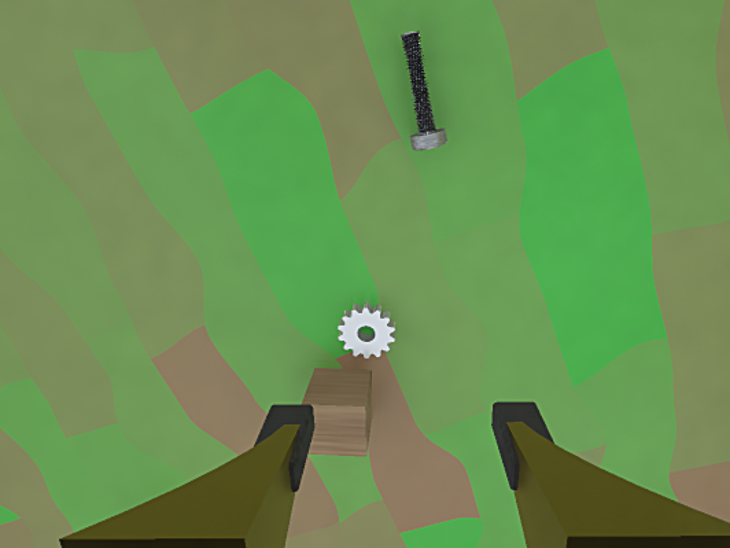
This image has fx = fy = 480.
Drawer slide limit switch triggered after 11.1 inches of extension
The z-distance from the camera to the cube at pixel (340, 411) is 9 inches.
